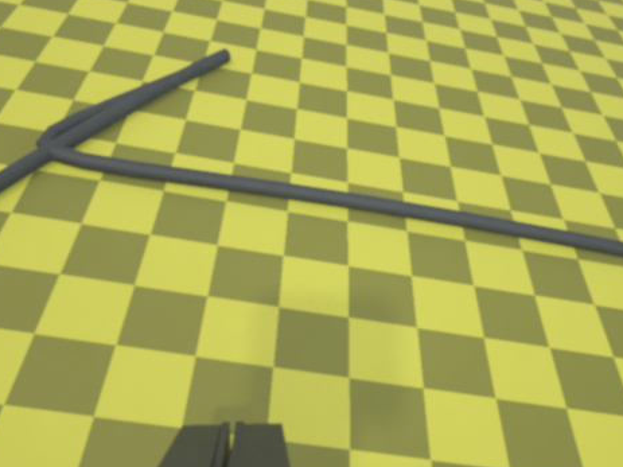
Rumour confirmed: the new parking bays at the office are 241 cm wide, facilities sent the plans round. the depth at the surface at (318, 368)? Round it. about 16 cm
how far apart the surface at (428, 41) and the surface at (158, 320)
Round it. about 20 cm
